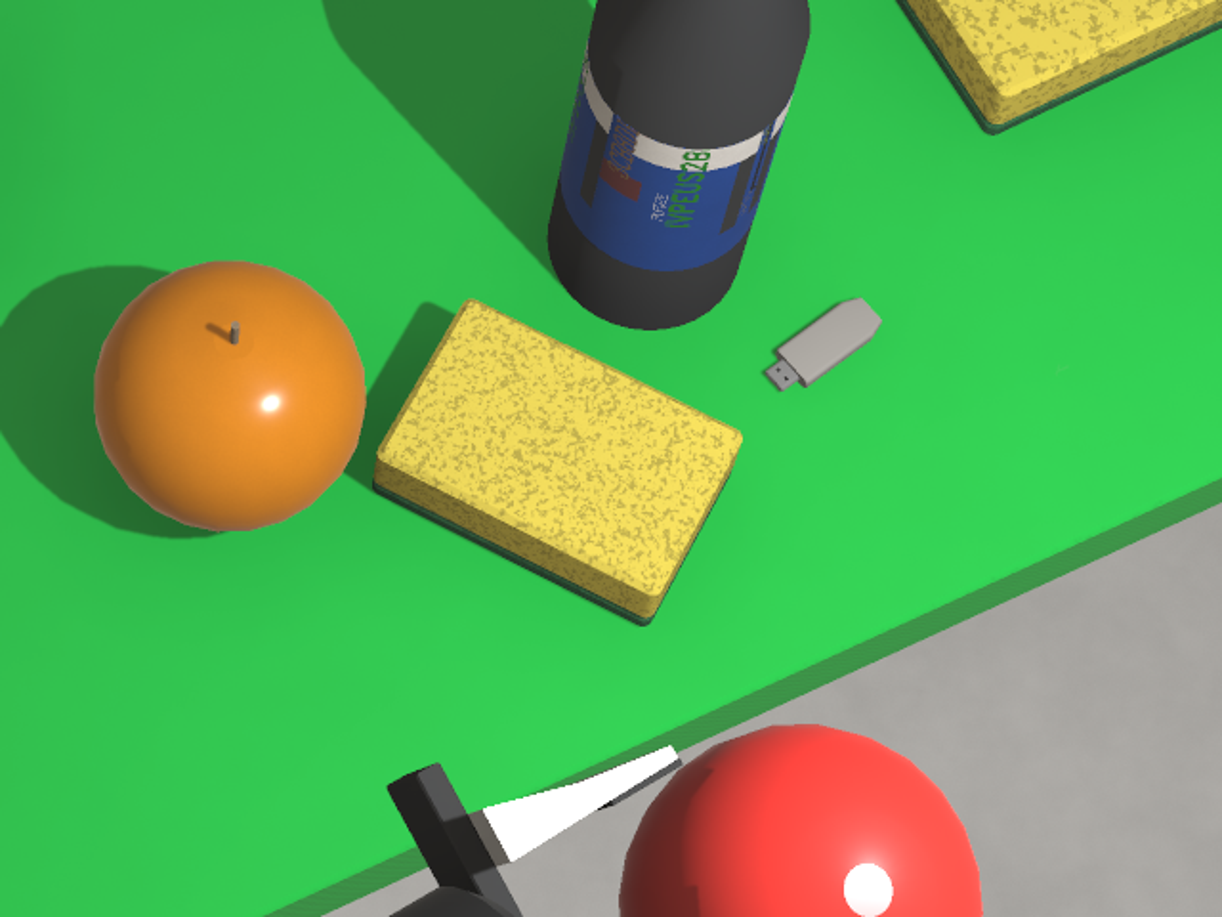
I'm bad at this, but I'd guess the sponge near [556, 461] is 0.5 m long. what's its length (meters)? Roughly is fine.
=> 0.1 m
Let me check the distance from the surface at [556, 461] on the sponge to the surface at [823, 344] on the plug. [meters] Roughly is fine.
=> 0.1 m
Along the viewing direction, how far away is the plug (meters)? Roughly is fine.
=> 1.3 m
